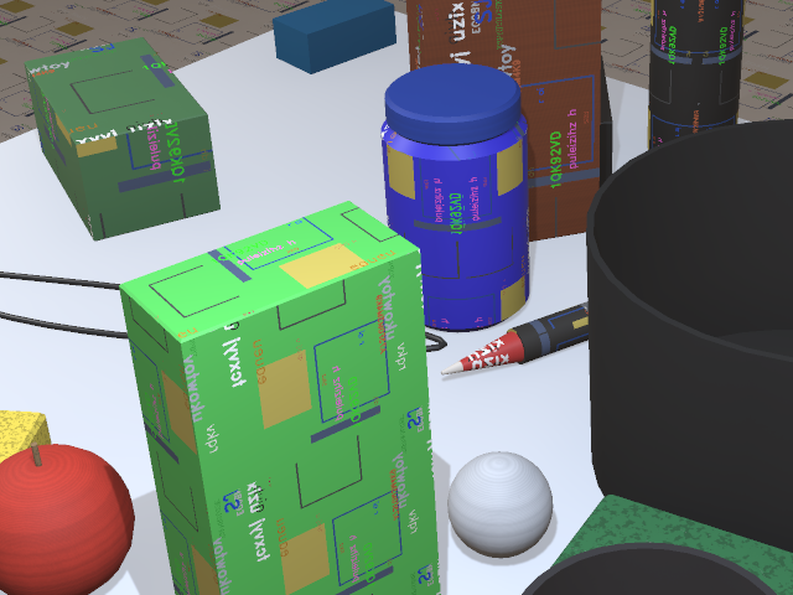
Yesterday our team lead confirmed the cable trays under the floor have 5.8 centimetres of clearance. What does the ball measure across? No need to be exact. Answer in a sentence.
For the ball, the width is 4 centimetres.
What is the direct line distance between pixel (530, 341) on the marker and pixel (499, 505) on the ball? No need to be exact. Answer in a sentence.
The distance from pixel (530, 341) on the marker to pixel (499, 505) on the ball is 15 centimetres.
